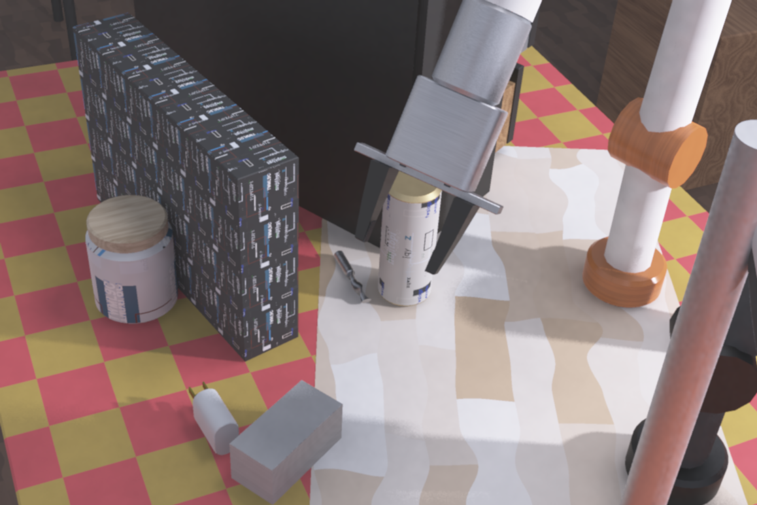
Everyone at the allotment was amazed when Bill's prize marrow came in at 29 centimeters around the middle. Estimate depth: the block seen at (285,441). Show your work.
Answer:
Physical size ≈ 5.9 cm
Edge pixels: (262, 415), (311, 466)
Size in pixels = √((311 − 262)² + (466 − 415)²) = 71 px
Focal length ≈ 1070 px
Depth = focal length × physical size / size in pixels = 1070 × 5.9 / 71 = 88.9 cm
